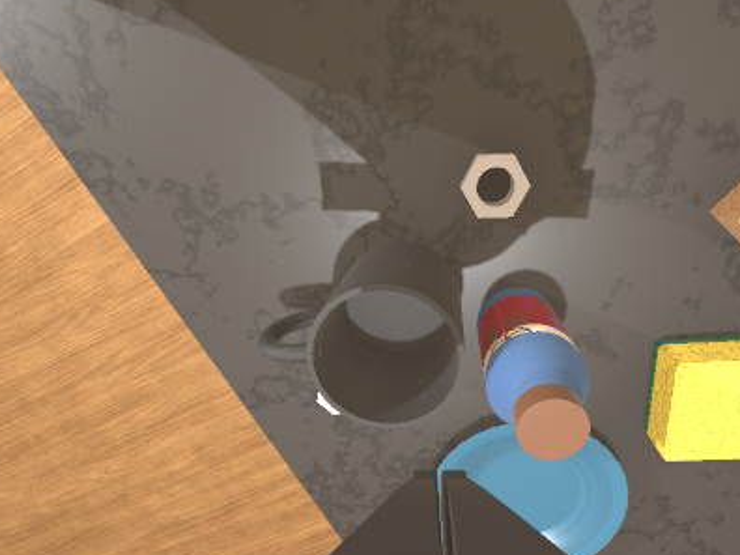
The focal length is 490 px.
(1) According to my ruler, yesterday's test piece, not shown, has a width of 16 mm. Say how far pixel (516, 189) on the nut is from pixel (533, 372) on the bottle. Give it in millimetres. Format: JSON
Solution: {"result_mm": 106}
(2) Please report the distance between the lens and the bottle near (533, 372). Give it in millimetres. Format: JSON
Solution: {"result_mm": 204}
